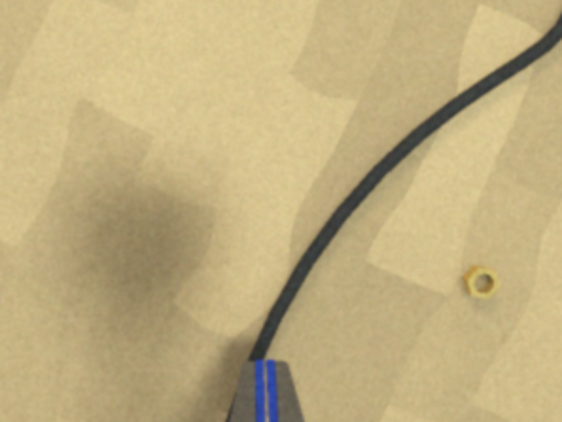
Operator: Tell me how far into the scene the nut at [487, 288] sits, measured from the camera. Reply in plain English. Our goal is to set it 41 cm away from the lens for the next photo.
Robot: Measured from the camera, the nut at [487, 288] is 19.3 cm away.
